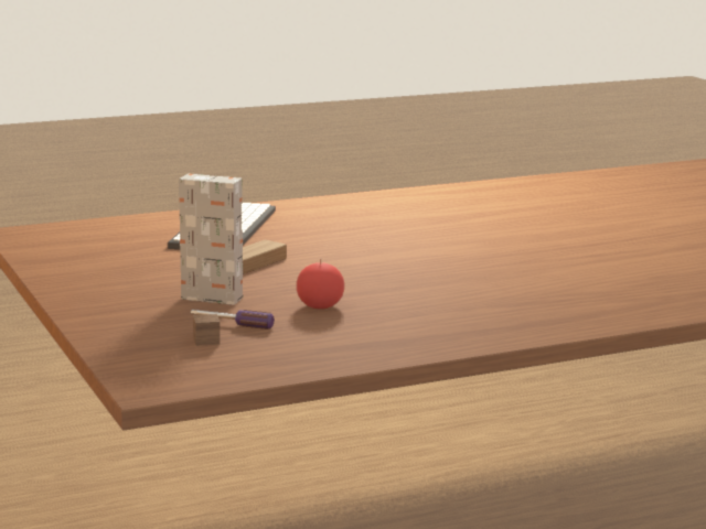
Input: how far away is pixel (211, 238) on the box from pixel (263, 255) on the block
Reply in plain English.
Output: As the crow flies, pixel (263, 255) on the block to pixel (211, 238) on the box is 0.23 meters.
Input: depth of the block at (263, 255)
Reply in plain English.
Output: The range from the camera to the block at (263, 255) is 2.61 meters.
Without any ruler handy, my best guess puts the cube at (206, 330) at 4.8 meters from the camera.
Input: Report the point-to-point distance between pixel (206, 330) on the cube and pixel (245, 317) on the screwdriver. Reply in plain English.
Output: The Euclidean distance from pixel (206, 330) on the cube to pixel (245, 317) on the screwdriver measures 0.09 meters.
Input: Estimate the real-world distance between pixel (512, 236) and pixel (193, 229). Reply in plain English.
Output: The 3D distance between pixel (512, 236) and pixel (193, 229) comes to 0.7 meters.
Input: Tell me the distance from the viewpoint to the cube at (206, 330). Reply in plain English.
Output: The cube at (206, 330) is at a depth of 2.22 meters.
